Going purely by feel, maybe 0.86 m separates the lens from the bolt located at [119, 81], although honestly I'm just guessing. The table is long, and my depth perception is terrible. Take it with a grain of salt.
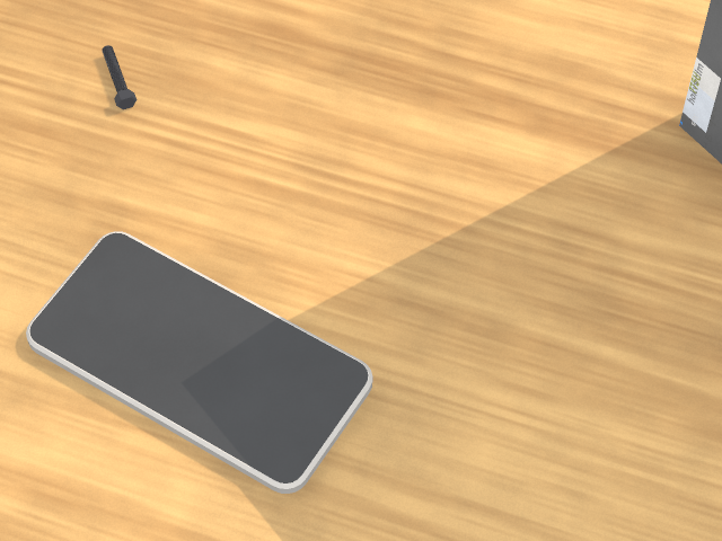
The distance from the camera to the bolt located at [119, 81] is 0.871 m.
